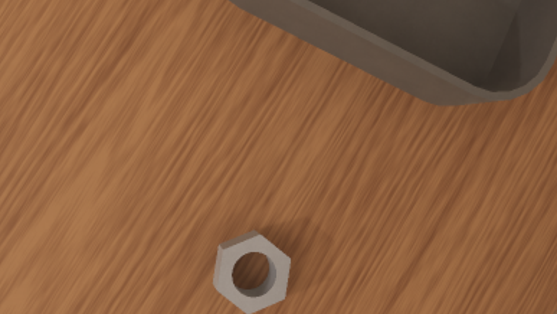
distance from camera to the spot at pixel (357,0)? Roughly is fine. Approx. 0.35 meters.
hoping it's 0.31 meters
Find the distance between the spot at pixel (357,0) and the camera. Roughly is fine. Approx. 0.35 meters.
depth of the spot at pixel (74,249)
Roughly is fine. Approx. 0.32 meters.
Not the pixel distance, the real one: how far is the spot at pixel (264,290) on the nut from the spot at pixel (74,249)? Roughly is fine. Approx. 0.09 meters.
